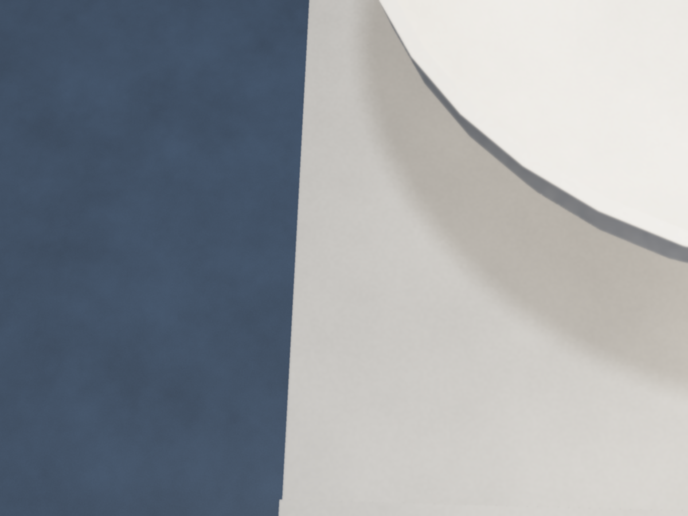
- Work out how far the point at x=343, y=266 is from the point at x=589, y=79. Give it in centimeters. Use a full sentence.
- Measured in 3D, the distance from the point at x=343, y=266 to the point at x=589, y=79 is 7.1 cm.
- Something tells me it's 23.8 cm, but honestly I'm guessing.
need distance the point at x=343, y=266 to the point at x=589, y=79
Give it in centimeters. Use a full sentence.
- Going straight from the point at x=343, y=266 to the point at x=589, y=79 covers 7.1 cm.
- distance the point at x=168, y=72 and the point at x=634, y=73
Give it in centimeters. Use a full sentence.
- The 3D distance between the point at x=168, y=72 and the point at x=634, y=73 comes to 74.2 cm.
